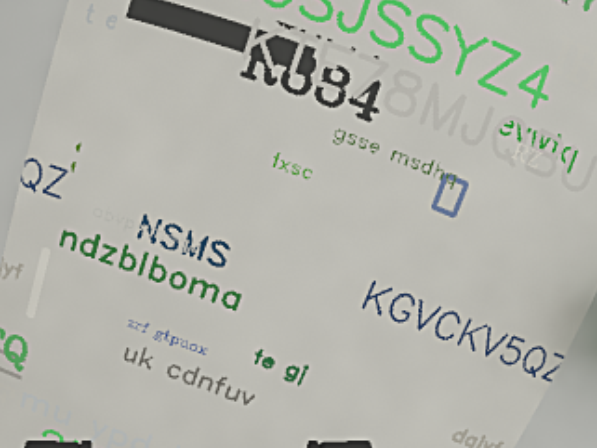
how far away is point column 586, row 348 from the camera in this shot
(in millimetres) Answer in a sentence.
Point column 586, row 348 sits about 241 millimeters away.

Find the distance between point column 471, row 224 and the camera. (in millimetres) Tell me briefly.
232 millimeters.

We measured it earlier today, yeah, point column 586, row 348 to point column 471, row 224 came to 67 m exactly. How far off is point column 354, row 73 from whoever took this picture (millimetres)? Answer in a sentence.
Its depth is about 222 millimeters.

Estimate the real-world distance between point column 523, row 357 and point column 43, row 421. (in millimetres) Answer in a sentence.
They're about 189 millimeters apart.

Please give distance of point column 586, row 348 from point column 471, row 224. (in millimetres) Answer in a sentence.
It looks closer to 67 millimeters, so I'd double-check that 67 m.

